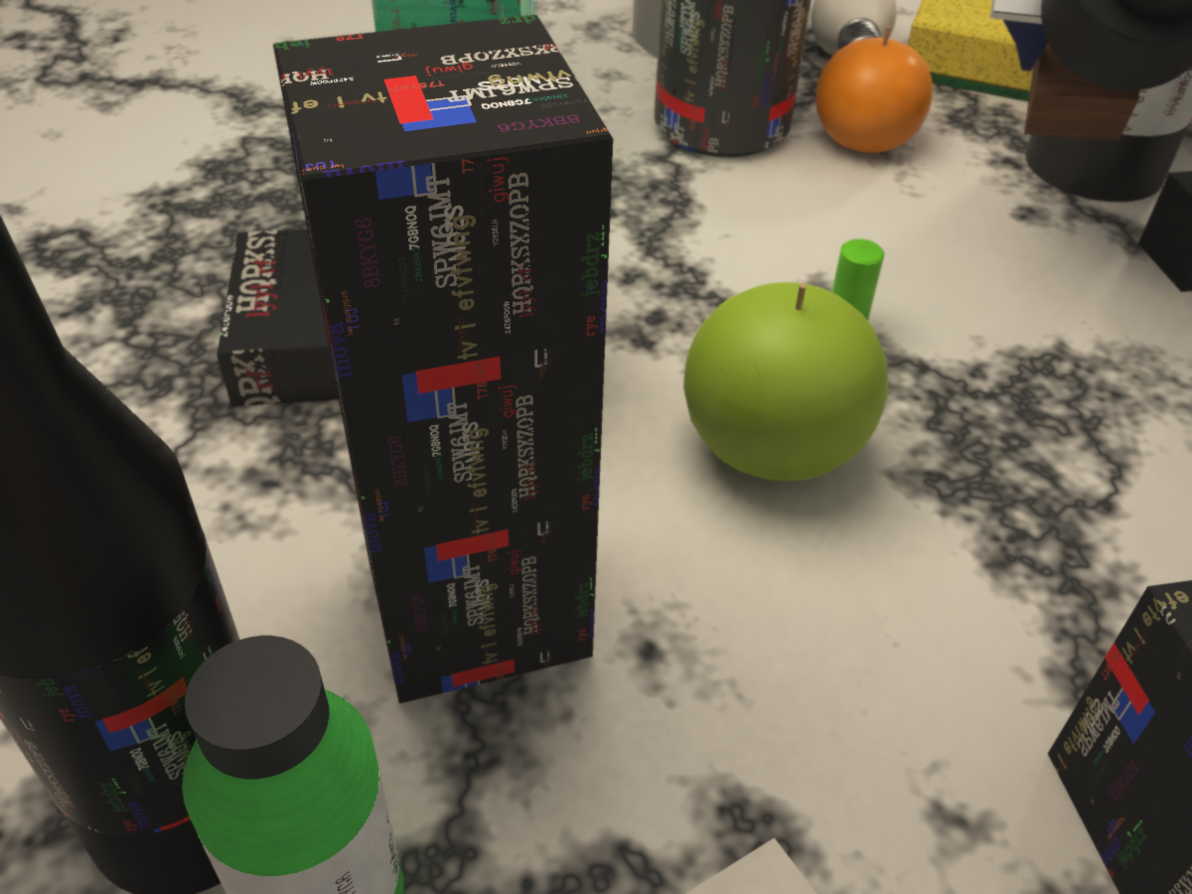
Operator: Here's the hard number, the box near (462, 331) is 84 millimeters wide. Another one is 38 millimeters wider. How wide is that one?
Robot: 122 millimeters
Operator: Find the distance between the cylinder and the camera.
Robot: 600 millimeters
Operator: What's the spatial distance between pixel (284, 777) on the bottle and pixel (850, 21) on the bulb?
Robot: 709 millimeters
